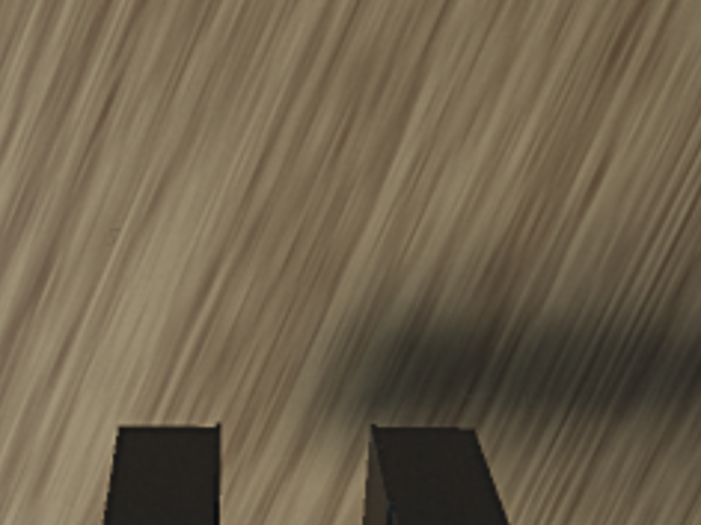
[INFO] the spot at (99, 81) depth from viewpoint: 16.2 centimeters
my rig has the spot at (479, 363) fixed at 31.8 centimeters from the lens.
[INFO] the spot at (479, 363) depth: 31.8 centimeters
